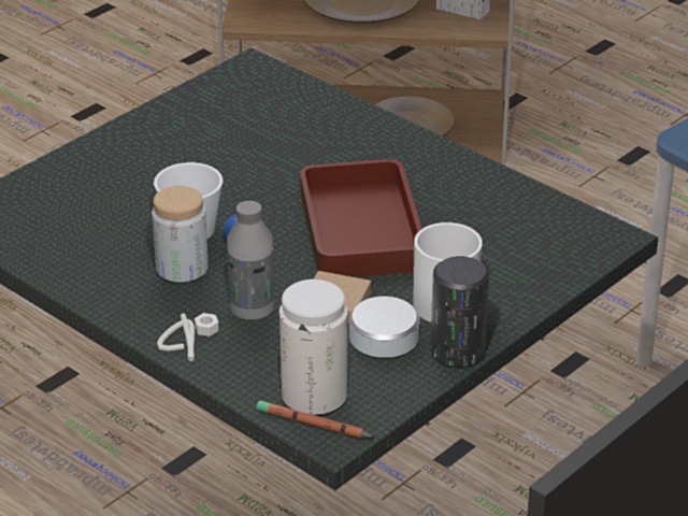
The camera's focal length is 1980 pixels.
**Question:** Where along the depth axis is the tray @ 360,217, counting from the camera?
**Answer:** Roughly 2.61 m.

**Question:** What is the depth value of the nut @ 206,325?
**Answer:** Roughly 2.41 m.

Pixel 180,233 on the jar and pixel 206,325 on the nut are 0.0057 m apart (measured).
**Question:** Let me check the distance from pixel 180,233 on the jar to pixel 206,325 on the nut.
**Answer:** I think there's been a mix-up: it looks like 0.13 m, not 0.0057 m.

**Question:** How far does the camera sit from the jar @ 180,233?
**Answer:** Roughly 2.45 m.

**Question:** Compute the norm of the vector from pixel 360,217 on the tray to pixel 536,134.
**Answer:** Roughly 1.54 m.

